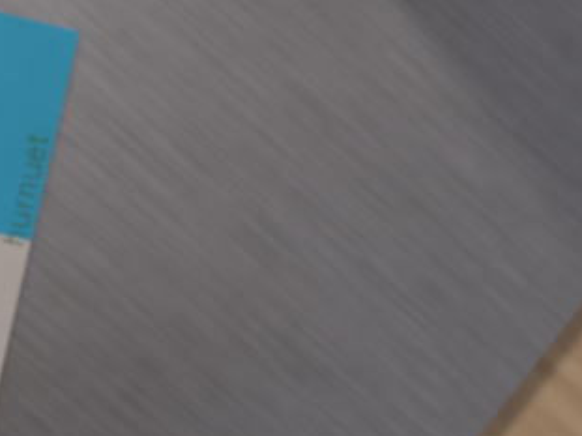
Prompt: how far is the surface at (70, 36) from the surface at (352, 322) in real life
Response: 64 millimetres.

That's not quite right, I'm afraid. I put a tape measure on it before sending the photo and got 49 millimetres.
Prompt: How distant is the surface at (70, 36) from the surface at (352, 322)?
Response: 49 millimetres.

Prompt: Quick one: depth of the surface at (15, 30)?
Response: 128 millimetres.

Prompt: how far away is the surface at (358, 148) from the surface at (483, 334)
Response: 28 millimetres.

